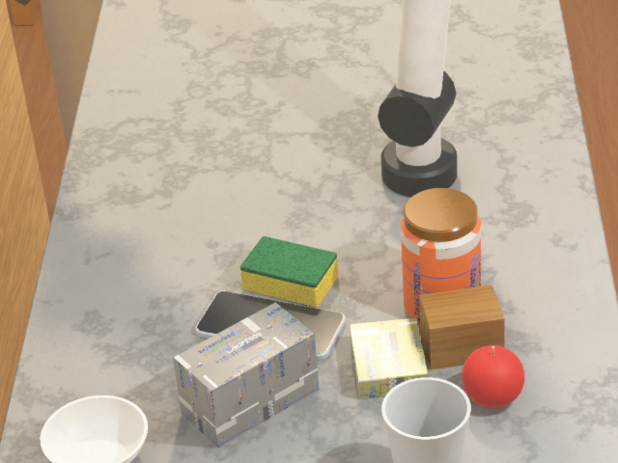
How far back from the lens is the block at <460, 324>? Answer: approximately 1.71m
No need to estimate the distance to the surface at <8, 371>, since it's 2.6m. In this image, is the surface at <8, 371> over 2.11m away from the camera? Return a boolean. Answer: true
